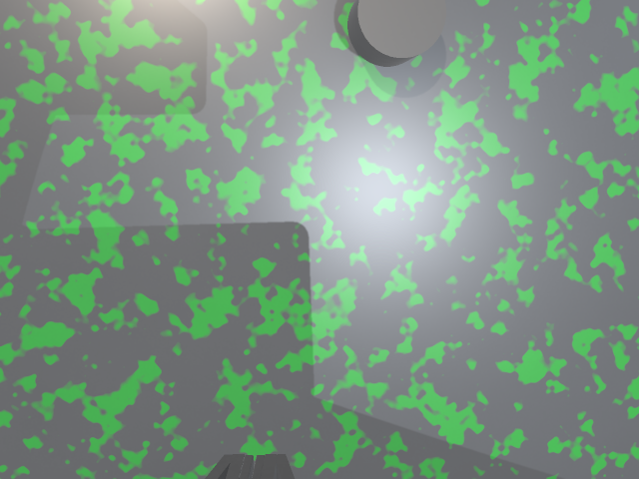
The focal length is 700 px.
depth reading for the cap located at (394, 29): 194mm
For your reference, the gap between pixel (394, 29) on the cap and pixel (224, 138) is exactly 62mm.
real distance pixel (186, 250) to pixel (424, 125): 86mm
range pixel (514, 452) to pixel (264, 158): 132mm
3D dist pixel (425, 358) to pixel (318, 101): 92mm
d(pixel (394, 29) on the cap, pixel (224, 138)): 62mm
